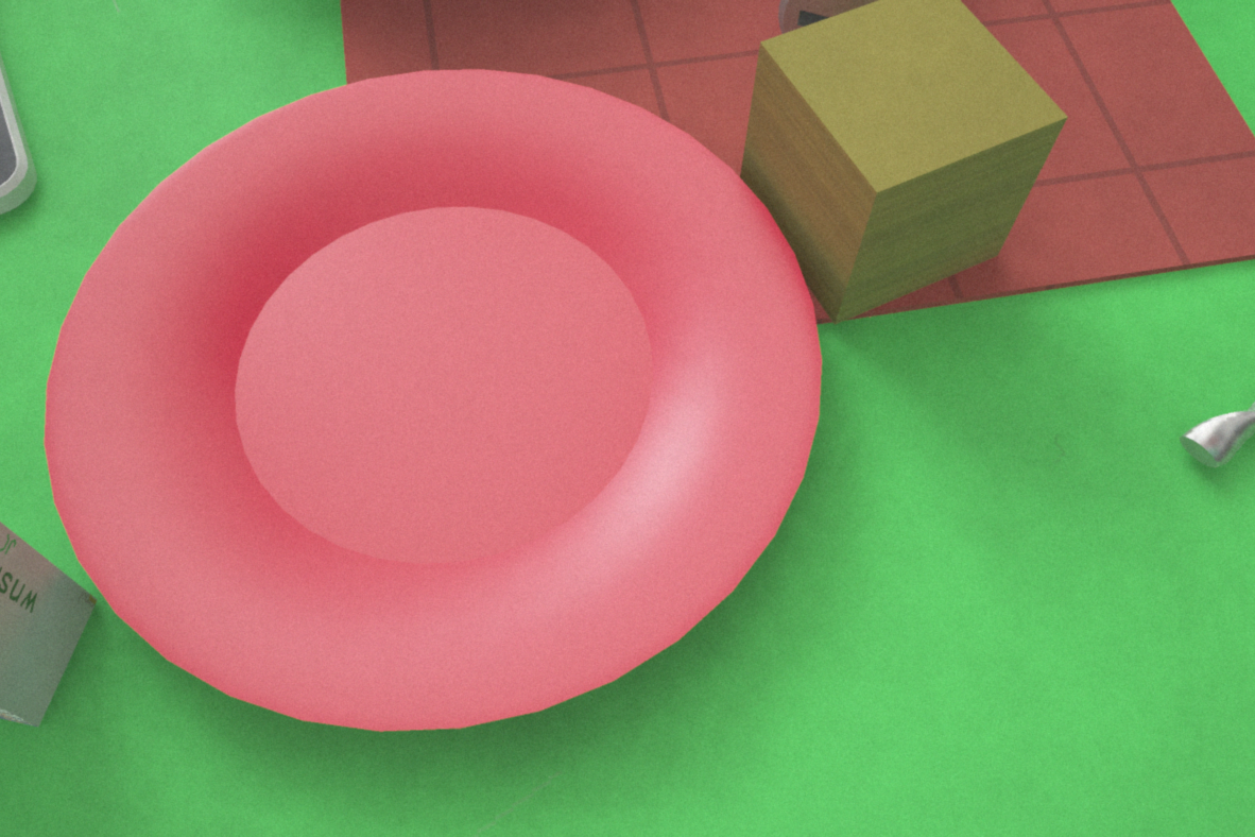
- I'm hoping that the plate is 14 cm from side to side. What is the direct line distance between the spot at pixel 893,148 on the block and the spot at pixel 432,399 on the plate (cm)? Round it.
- Close to 11 cm.
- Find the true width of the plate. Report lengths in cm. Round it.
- Around 17 cm, I'd say.
